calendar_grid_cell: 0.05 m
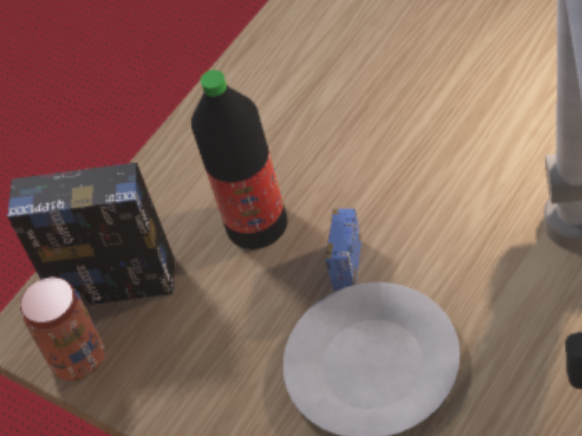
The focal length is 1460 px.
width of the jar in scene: 0.07 m.
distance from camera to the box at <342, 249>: 1.92 m.
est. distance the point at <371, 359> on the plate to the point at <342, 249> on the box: 0.15 m.
